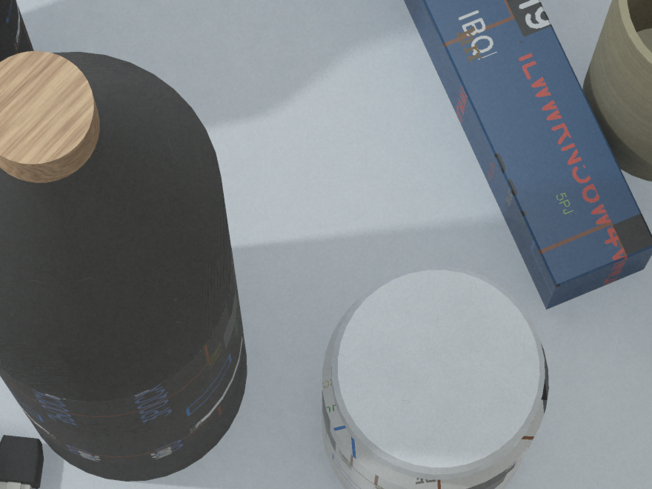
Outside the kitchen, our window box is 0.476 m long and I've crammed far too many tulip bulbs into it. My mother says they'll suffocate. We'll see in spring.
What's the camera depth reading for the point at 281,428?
0.848 m
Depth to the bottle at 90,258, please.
0.594 m
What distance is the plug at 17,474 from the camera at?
0.83 m
